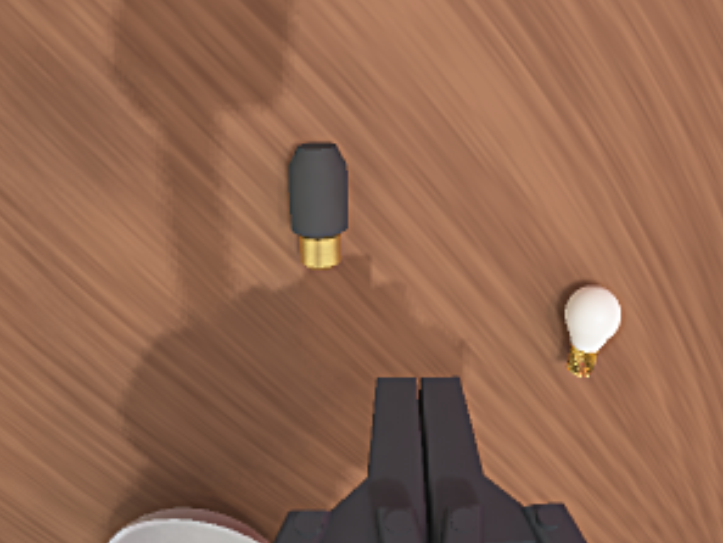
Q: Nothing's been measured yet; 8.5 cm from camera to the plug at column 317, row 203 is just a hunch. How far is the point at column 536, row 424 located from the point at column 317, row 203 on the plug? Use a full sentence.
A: From the point at column 317, row 203 on the plug to the point at column 536, row 424 it is 14.9 cm.
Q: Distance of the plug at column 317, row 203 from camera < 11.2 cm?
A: No
